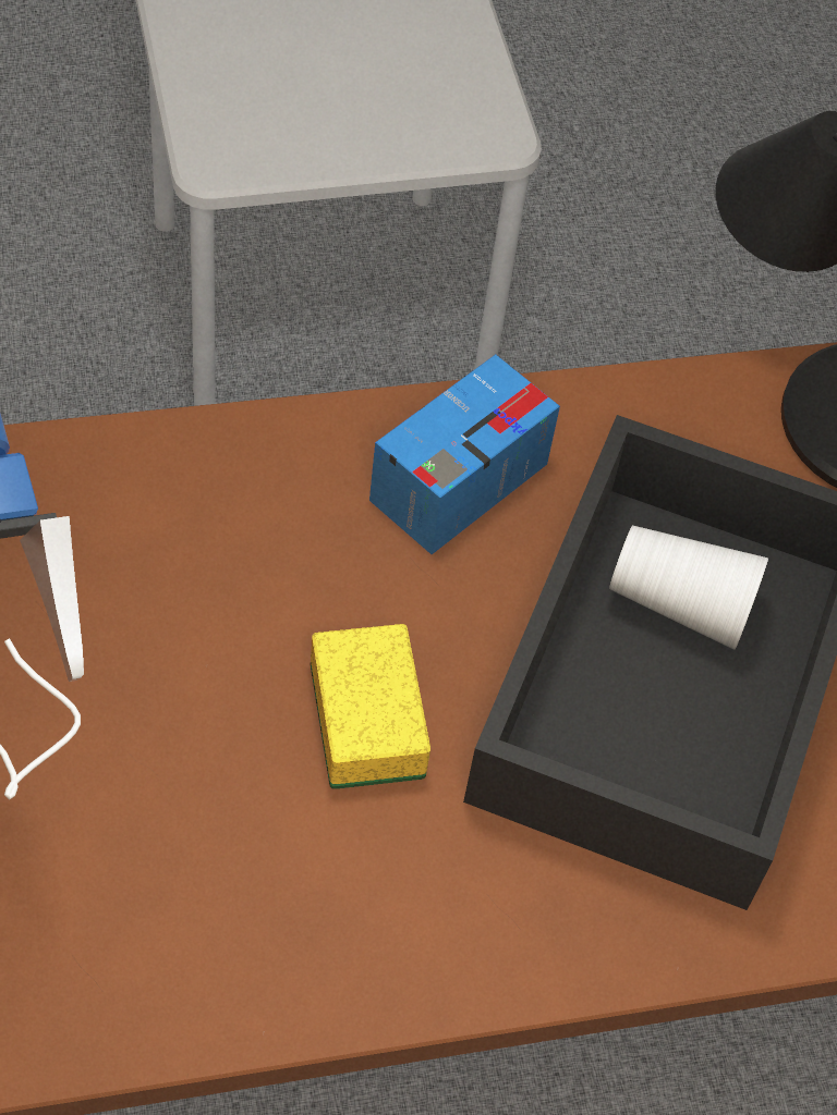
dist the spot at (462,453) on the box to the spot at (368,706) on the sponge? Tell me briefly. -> I get 0.7 feet.
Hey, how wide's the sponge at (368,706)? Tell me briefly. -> Close to 0.2 feet.
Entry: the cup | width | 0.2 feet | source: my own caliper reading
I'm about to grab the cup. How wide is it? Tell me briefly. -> 0.2 feet
